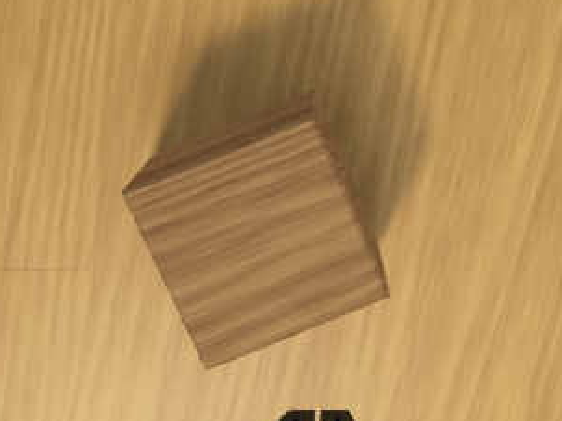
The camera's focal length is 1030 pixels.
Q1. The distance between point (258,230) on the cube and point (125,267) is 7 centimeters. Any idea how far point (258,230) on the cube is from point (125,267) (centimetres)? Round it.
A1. 7 centimeters

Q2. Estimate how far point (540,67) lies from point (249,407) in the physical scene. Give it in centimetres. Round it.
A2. approx. 14 centimeters

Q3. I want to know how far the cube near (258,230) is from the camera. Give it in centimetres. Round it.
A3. approx. 25 centimeters

